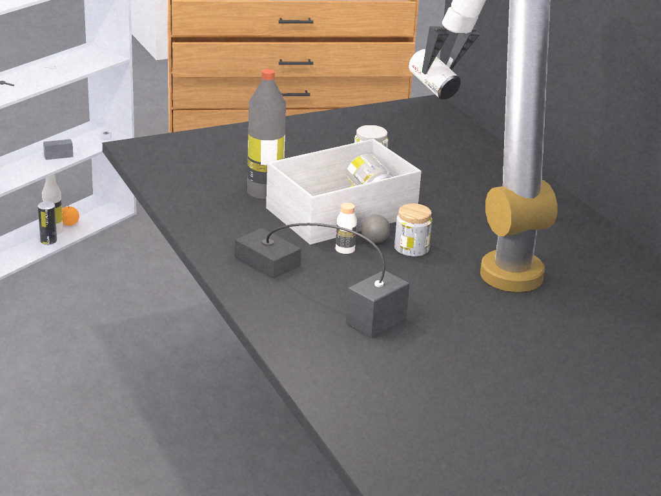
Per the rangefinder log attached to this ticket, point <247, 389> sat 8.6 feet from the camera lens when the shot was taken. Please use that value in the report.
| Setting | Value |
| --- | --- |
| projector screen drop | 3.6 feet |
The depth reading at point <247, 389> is 8.6 feet.
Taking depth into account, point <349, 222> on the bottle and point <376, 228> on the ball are 0.2 feet apart.
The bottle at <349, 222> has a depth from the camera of 7 feet.
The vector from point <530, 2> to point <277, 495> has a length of 3.3 feet.
